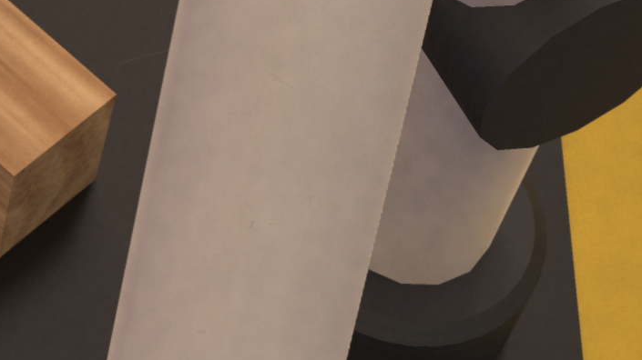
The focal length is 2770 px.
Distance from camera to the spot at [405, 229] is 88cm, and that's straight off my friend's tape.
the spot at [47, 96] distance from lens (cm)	90.9
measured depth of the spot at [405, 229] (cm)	88
